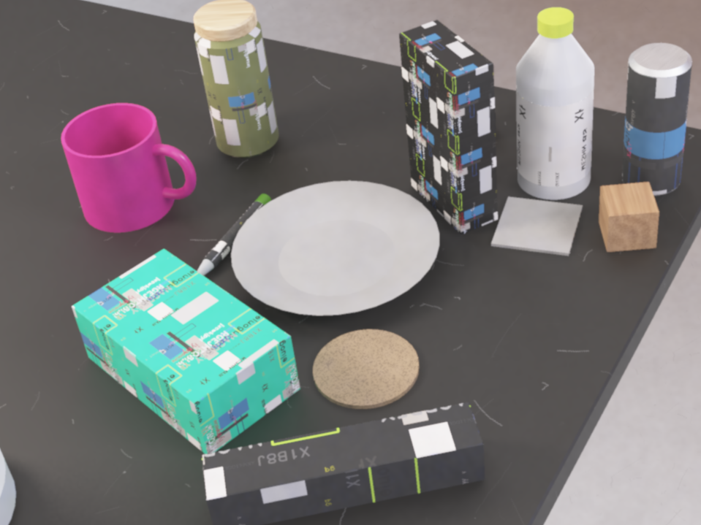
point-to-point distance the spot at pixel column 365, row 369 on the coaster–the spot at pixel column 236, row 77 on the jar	0.339 m
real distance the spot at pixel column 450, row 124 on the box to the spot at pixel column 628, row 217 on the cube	0.17 m
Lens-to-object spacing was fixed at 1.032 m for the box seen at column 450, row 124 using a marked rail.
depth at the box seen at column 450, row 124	1.032 m
